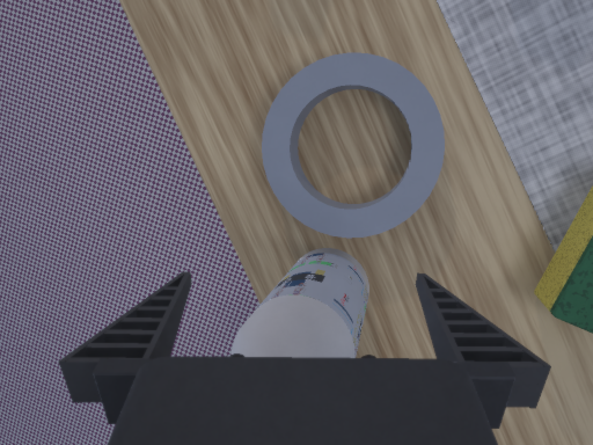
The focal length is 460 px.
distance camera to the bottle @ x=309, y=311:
20.7 centimetres
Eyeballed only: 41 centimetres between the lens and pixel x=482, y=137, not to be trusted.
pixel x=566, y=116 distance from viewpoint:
27.2 centimetres
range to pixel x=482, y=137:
28.6 centimetres
